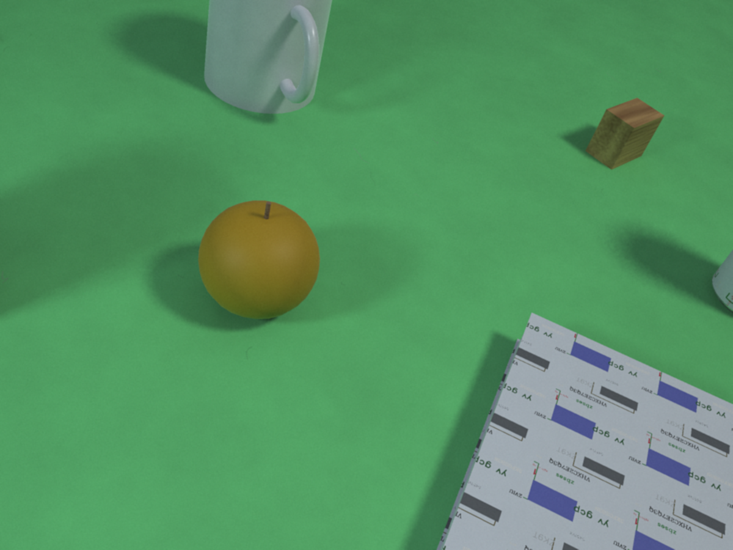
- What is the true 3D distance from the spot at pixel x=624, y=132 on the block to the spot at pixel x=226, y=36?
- Approximately 0.318 m.
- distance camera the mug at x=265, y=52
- Looks like 0.531 m.
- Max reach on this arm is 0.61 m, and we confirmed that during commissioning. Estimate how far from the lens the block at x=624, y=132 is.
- About 0.596 m from the camera.
